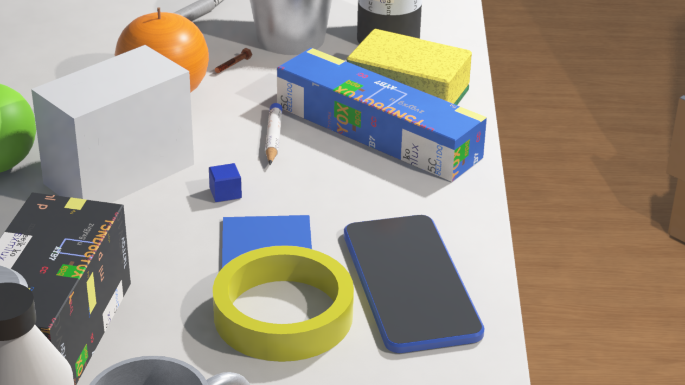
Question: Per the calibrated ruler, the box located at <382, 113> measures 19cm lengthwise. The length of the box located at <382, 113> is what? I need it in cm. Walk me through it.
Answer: Real span ≈ 19.0 cm (as stated)
No estimate is needed, so the answer is 19.0 cm.
